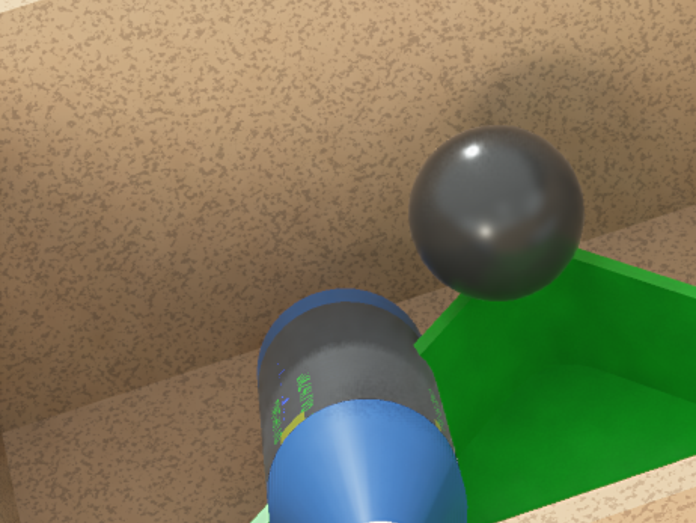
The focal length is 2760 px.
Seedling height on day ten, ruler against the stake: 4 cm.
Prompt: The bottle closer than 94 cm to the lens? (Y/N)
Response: Y

